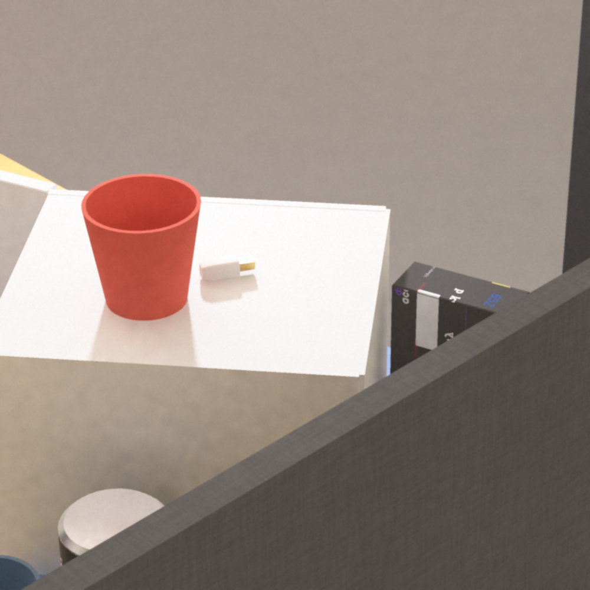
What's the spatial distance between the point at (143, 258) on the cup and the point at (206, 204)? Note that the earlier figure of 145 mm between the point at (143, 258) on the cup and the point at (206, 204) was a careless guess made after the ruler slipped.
around 182 mm
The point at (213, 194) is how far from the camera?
around 3676 mm
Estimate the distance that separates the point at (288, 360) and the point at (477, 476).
around 238 mm
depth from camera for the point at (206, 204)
around 1462 mm
